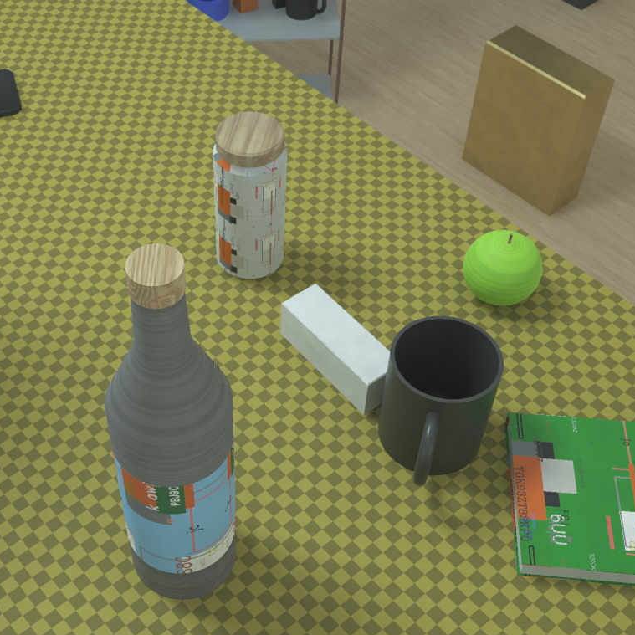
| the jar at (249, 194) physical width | 5.9 centimetres |
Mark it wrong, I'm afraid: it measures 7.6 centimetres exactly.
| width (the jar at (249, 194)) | 7.6 centimetres |
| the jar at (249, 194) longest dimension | 19.1 centimetres |
